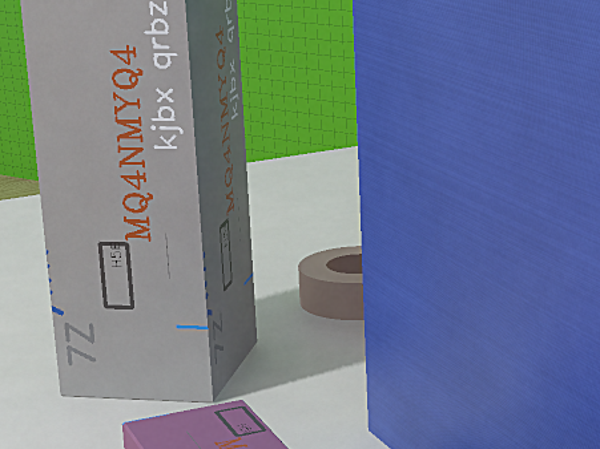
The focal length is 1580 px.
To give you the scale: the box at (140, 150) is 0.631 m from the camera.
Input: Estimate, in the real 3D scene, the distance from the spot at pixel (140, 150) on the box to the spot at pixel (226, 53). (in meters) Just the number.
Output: 0.063
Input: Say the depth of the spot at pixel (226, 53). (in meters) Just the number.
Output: 0.665
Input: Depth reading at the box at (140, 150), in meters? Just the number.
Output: 0.631
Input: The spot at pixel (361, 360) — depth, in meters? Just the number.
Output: 0.695
